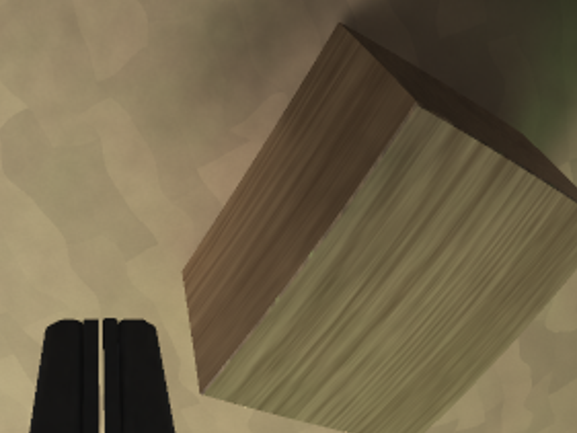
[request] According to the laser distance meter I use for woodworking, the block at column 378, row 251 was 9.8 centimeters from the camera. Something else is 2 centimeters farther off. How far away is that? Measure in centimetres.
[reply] It works out to 11.8 centimeters.
